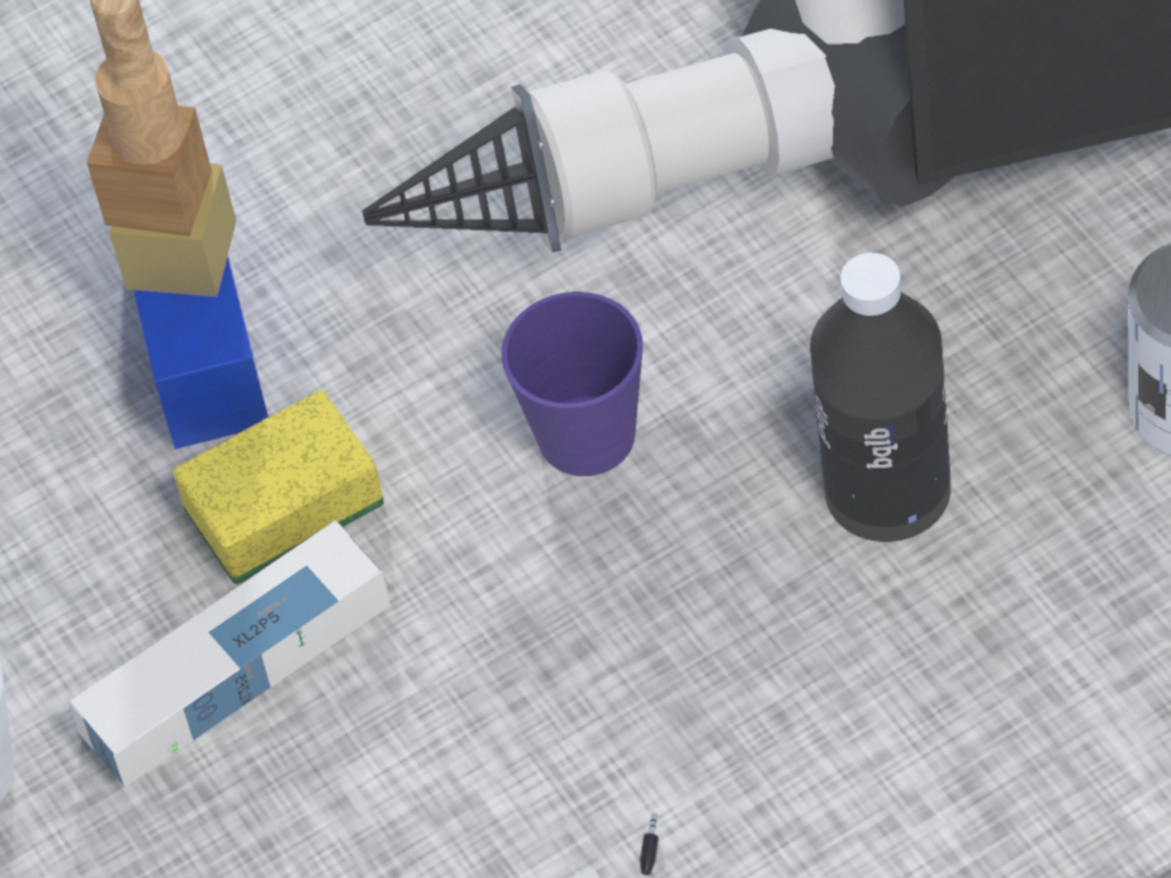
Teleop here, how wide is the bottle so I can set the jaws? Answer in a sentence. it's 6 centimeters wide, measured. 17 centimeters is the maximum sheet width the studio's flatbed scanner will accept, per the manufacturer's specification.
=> In reality, the bottle is 6 centimeters wide.
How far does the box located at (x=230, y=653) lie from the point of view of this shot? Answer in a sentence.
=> The distance between the lens and the box located at (x=230, y=653) is 231 centimeters.
